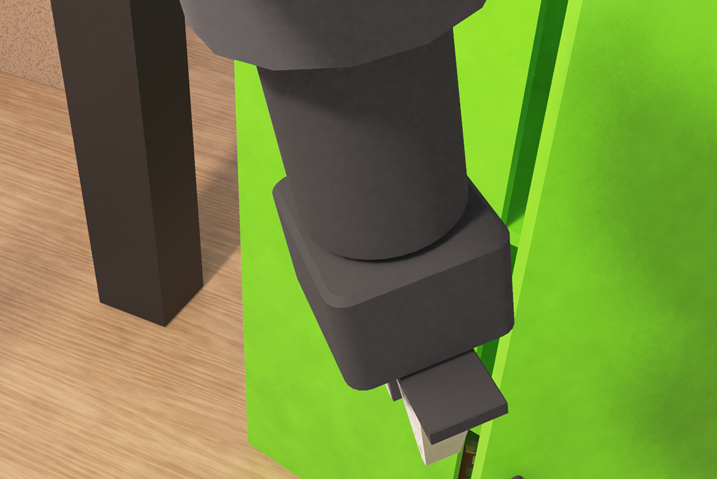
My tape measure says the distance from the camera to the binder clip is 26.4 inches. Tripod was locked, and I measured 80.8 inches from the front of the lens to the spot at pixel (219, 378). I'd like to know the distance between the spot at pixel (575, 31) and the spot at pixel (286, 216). 12.8 inches
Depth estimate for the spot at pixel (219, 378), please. 80.8 inches
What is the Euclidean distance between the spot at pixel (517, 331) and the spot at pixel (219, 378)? 54.3 inches
